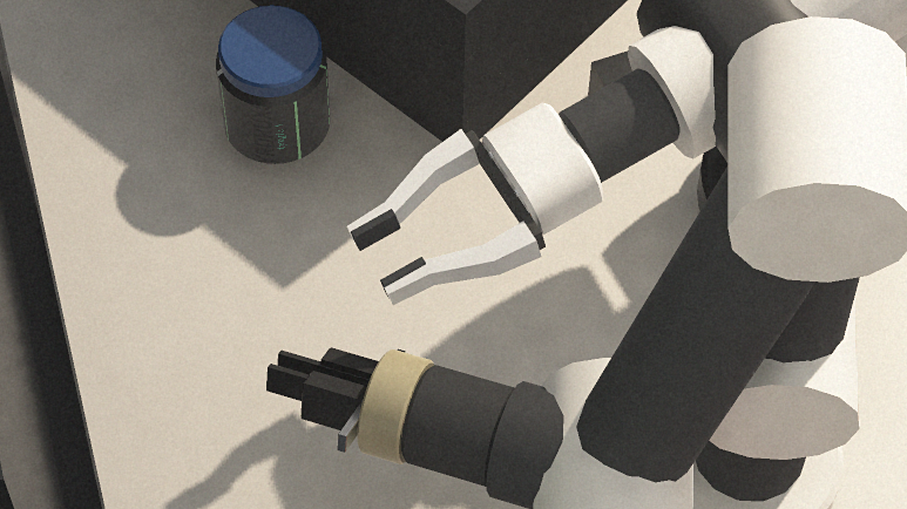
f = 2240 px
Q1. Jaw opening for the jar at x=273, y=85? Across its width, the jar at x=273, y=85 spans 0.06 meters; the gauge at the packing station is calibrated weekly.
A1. 0.06 meters wide.

